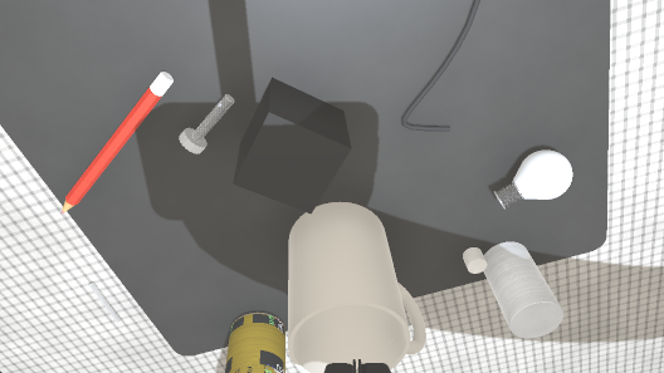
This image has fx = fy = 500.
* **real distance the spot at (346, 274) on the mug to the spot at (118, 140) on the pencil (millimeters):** 187
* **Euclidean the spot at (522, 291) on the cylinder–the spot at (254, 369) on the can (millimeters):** 228
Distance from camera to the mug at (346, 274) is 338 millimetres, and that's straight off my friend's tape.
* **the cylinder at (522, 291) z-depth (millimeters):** 396
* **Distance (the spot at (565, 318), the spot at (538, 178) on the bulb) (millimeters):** 215
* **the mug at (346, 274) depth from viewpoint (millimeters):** 338
